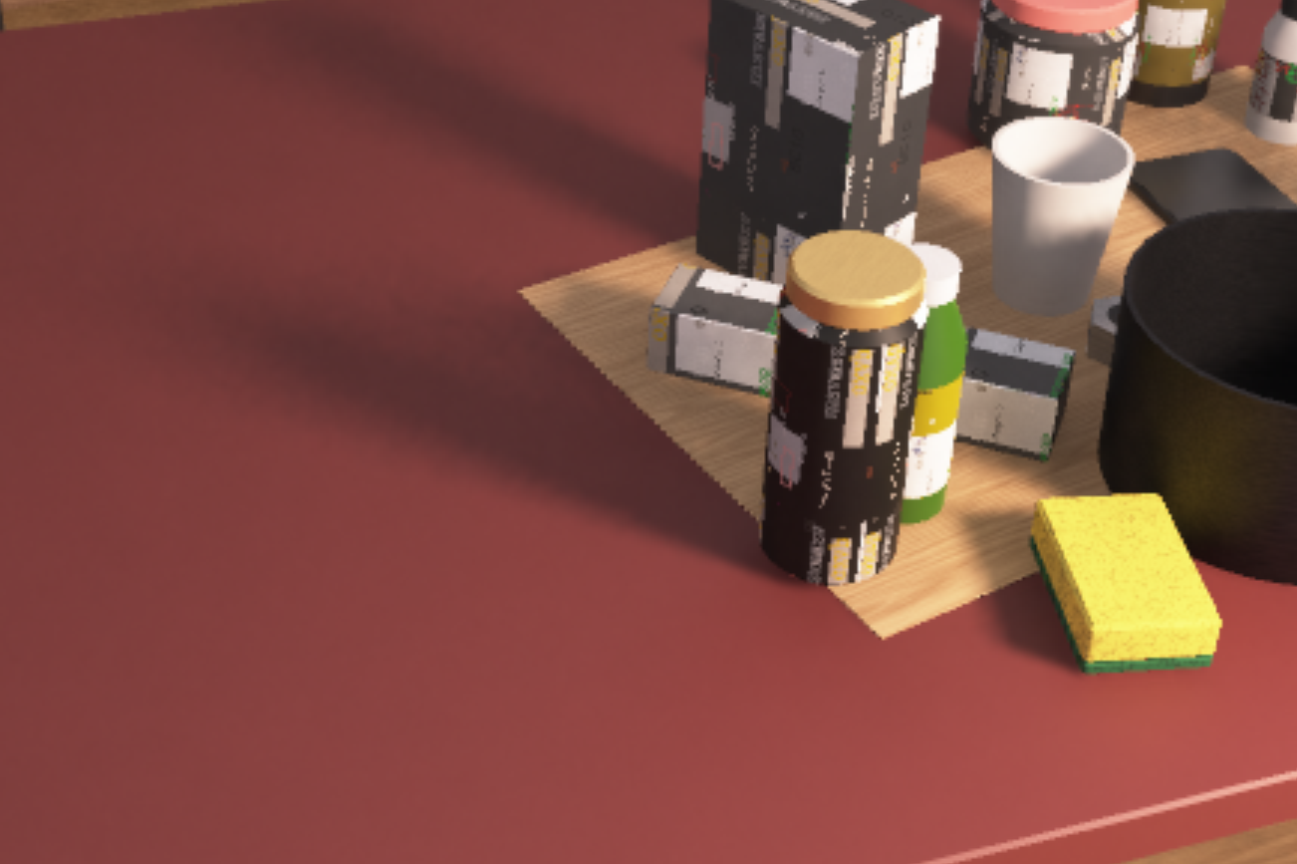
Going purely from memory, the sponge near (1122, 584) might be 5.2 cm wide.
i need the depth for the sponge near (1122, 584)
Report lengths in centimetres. roughly 96.1 cm
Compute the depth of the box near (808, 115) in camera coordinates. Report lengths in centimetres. roughly 111 cm
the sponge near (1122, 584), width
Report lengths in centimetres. roughly 6.4 cm
